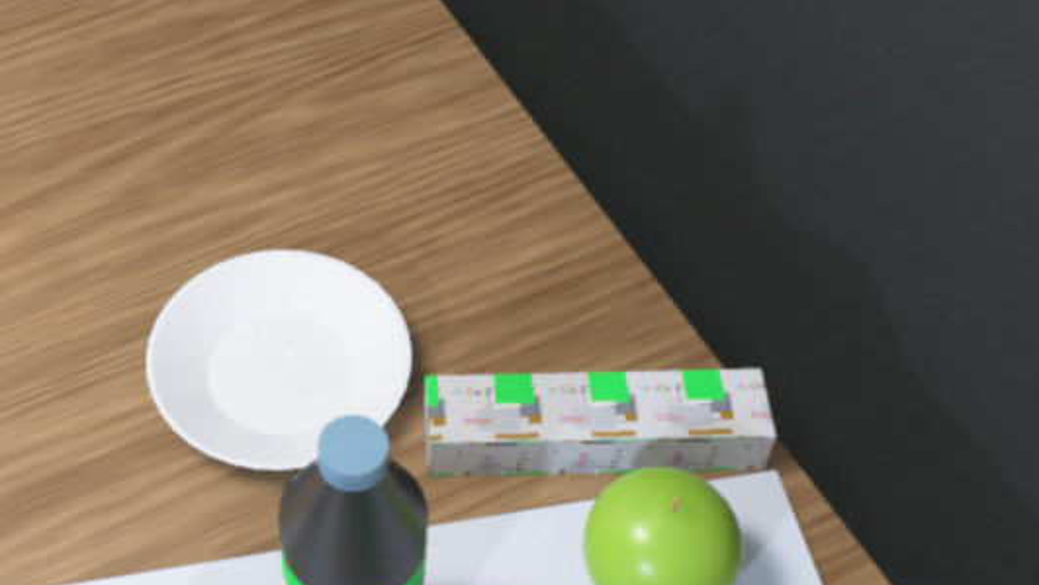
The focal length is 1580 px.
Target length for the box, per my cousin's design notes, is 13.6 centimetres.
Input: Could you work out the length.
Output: Approximately 19 centimetres.
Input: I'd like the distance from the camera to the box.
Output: Approximately 86.7 centimetres.
